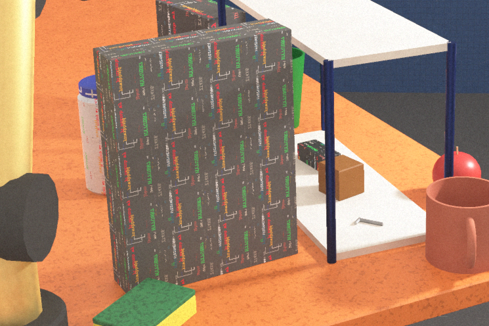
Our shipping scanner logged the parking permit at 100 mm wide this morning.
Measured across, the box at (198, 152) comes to 216 mm.
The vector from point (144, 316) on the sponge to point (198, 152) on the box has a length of 188 mm.
